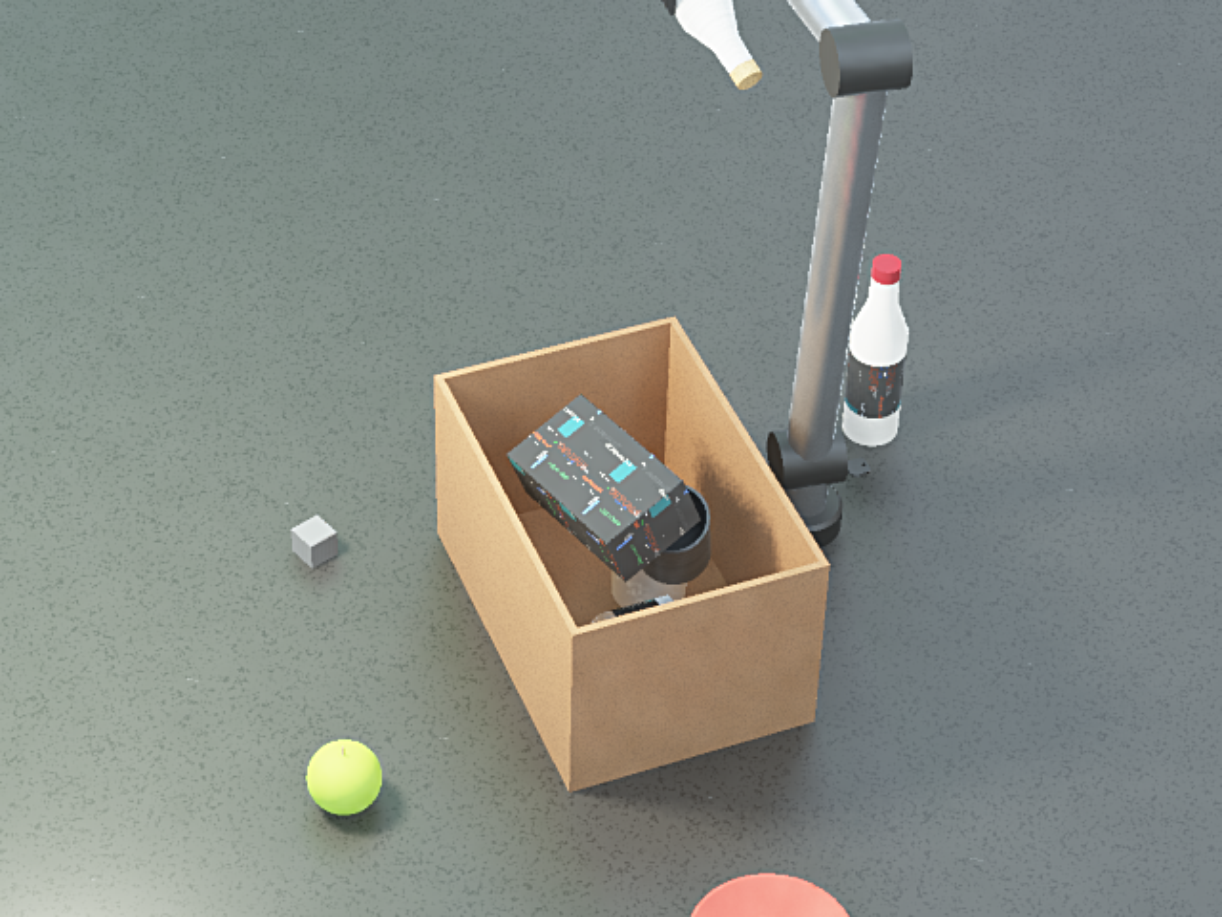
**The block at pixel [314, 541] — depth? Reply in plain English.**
Looks like 331 cm.

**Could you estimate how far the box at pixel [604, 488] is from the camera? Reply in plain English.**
311 cm, roughly.

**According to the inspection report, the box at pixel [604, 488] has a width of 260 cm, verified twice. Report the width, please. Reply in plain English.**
260 cm can't be right. It looks like about 11 cm.

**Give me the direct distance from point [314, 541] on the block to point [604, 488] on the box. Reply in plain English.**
My estimate is 36 cm.

